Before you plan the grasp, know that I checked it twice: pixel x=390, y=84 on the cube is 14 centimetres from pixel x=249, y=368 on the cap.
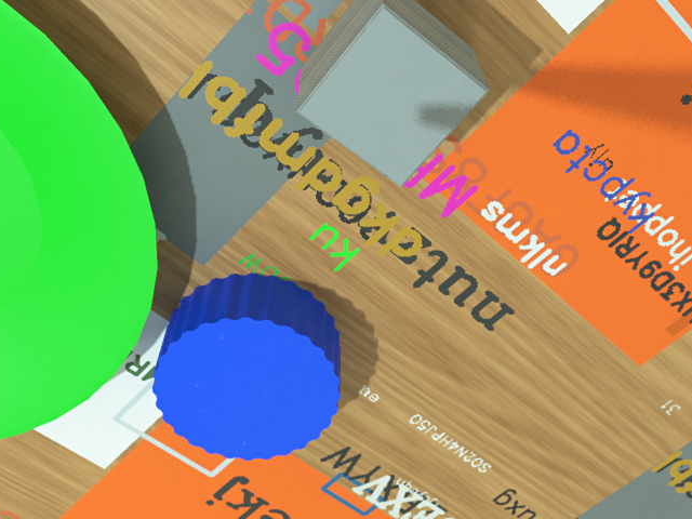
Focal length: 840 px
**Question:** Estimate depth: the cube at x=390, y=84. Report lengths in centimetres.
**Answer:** ~27.3 centimetres.

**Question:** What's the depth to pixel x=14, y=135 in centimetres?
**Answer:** ~32.4 centimetres.

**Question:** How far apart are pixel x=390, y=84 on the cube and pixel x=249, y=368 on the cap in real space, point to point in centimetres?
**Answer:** 14 centimetres.

